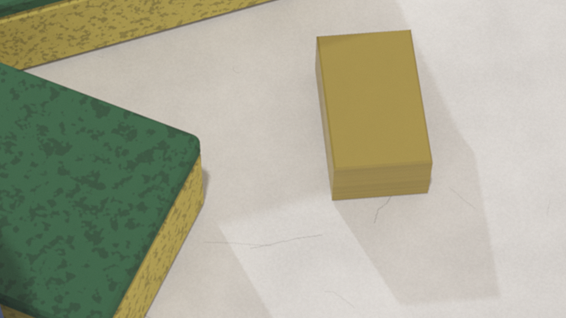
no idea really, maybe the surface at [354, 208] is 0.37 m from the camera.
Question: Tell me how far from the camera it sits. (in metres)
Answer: 0.512

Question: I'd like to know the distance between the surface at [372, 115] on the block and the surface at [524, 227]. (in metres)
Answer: 0.056

